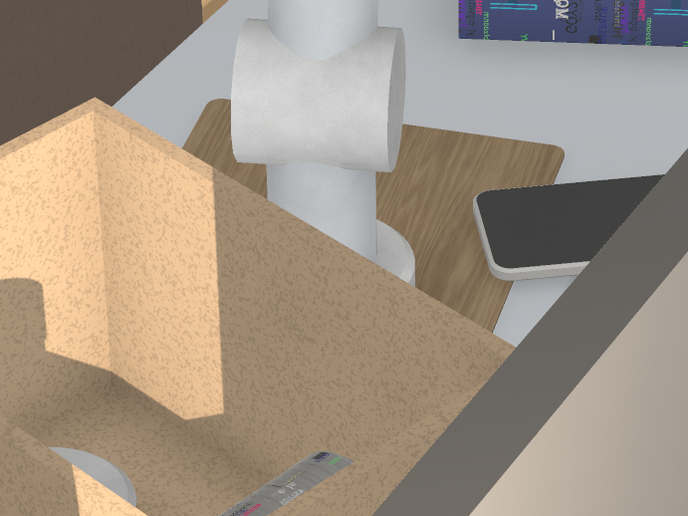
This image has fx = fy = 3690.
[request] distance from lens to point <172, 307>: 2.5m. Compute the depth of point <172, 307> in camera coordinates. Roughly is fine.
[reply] It's 2.5m away.
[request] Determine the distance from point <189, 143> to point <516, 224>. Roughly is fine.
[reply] It comes to 0.3m.
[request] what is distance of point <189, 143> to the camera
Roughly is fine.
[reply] 2.9m.
